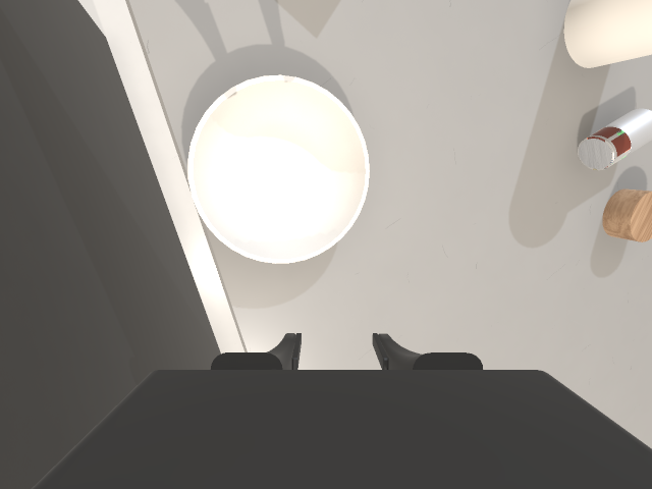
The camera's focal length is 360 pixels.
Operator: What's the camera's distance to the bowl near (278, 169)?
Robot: 0.251 m
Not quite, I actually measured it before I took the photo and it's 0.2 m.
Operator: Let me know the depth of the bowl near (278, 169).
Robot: 0.2 m
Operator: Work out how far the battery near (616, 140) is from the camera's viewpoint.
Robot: 0.251 m
